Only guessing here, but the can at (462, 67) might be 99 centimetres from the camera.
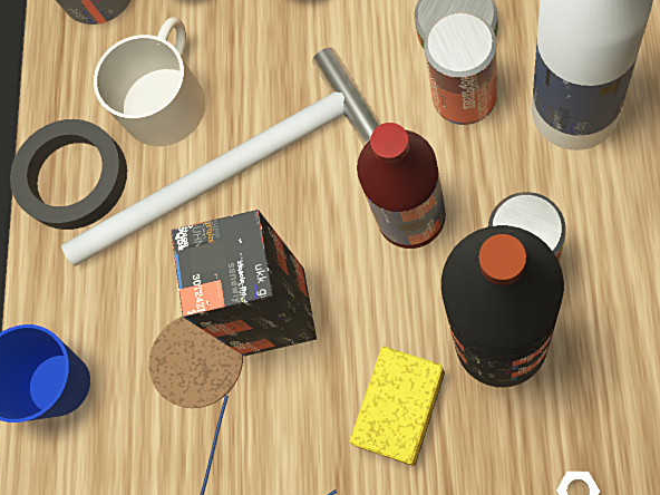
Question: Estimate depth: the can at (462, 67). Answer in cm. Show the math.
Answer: Physical size ≈ 6.2 cm
Edges: (427, 70), (496, 66)
Size in pixels = √((496 − 427)² + (70 − 66)²) = 69 px
Focal length ≈ 990 px
Distance = focal length × physical size / size in pixels = 990 × 6.2 / 69 = 89.0 cm
